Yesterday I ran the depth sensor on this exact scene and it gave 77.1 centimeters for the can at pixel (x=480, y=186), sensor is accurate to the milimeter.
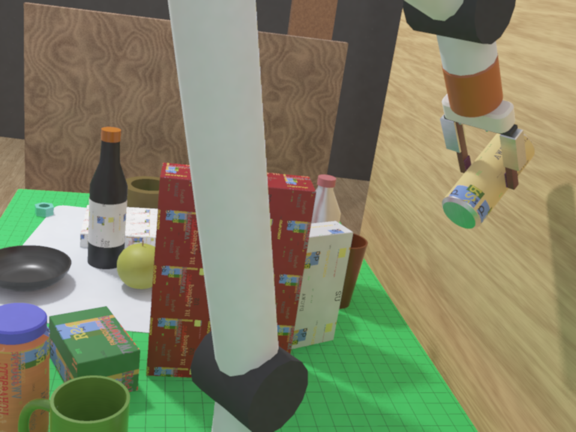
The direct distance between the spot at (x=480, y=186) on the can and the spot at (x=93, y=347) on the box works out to 49.8 centimeters.
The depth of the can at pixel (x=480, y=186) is 77.1 centimeters.
